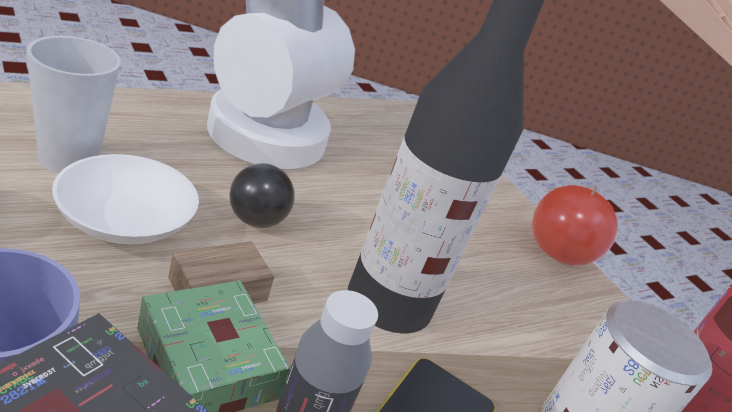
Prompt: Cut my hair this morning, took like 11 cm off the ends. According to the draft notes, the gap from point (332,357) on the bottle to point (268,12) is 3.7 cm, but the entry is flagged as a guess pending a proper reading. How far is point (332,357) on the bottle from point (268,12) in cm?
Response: 37.1 cm

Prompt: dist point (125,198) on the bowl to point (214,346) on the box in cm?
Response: 20.1 cm

